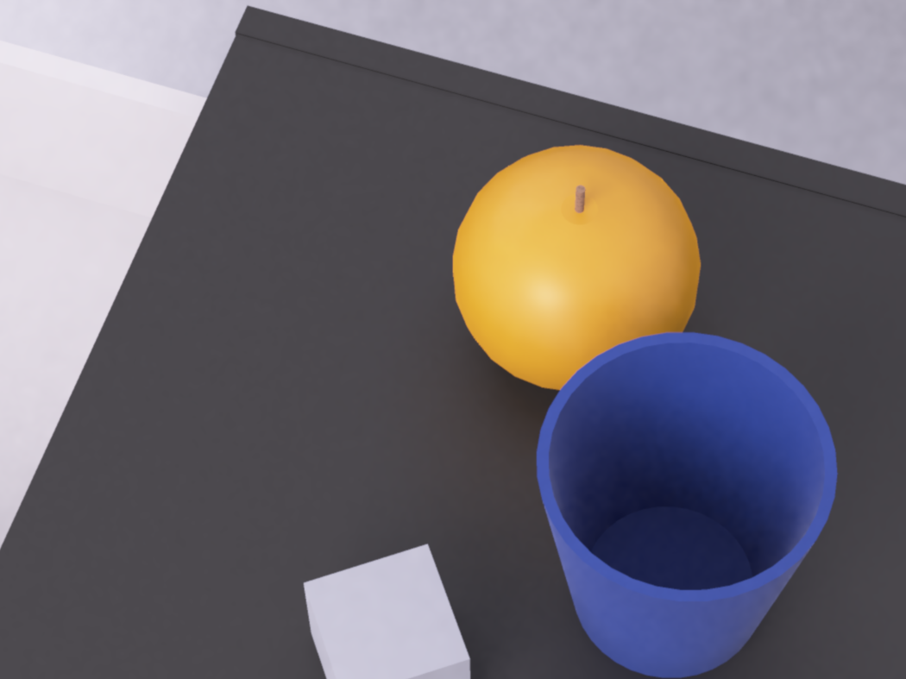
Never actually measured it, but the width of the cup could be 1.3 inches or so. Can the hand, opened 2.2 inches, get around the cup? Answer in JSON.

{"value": false}

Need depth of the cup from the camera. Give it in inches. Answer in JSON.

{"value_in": 28.7}

